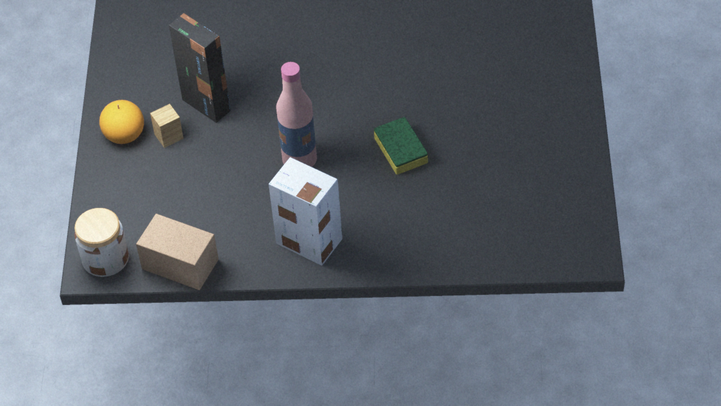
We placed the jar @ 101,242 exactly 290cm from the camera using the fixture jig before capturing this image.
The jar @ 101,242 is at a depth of 290cm.
